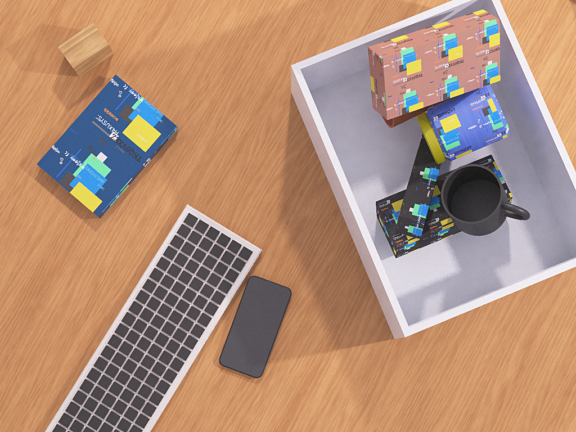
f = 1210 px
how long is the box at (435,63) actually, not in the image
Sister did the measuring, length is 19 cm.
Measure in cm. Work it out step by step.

Real size = 19.0 cm (given)
No estimate is needed, so the answer is 19.0 cm.
